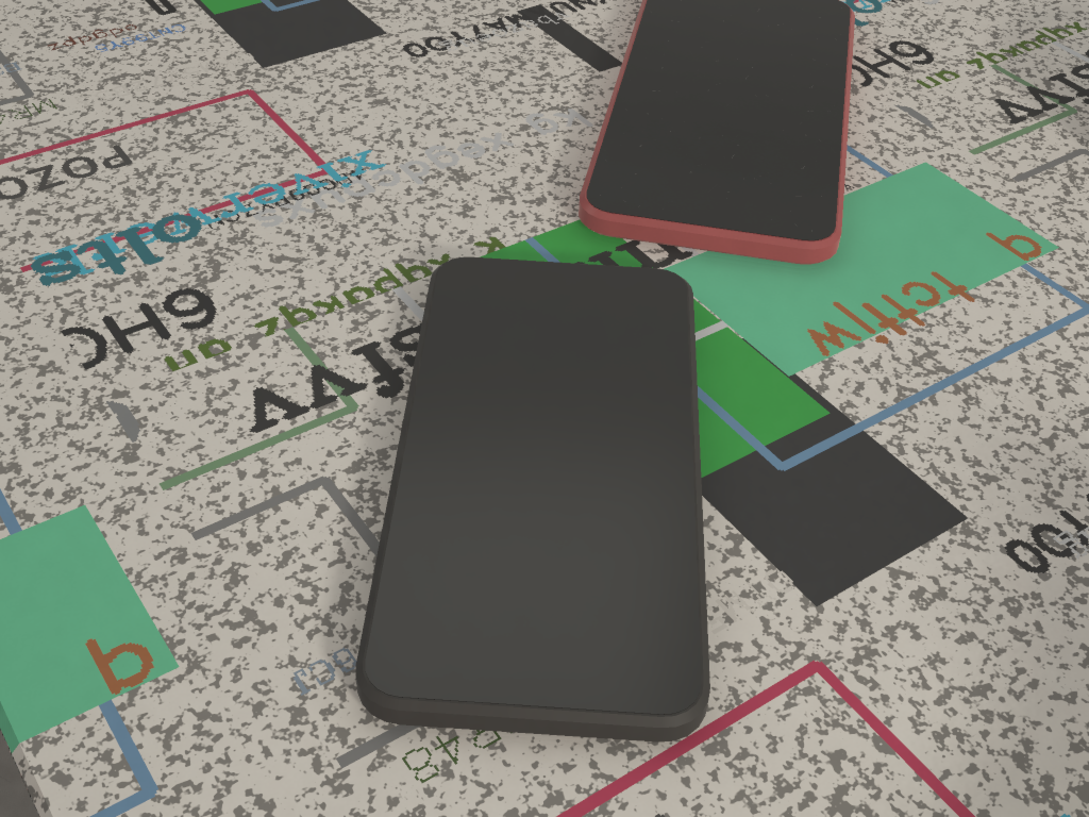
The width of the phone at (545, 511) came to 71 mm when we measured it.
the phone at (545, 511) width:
71 mm
